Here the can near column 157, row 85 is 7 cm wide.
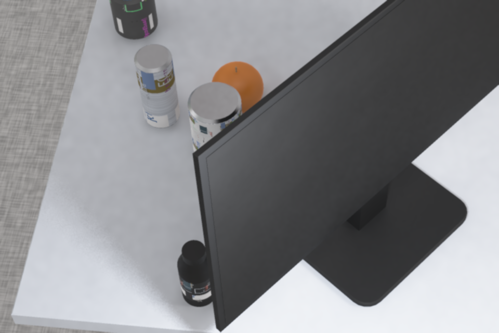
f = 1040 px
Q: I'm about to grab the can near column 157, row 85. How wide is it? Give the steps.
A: Physical span = 7.0 cm (your figure)
Answer: 7.0 cm
